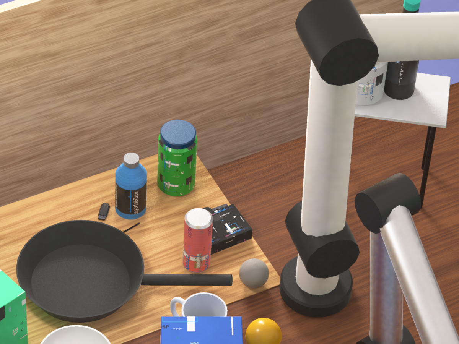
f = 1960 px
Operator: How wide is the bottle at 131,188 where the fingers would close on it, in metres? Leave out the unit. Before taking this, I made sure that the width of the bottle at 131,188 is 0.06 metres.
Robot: 0.06
